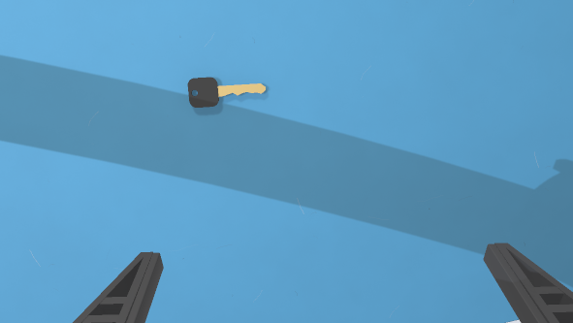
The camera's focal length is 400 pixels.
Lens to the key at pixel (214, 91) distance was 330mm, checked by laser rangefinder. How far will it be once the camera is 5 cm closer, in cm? 28 cm.
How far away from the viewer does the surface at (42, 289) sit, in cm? 34.3 cm.
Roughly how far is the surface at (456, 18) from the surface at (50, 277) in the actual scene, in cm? 41.6 cm.
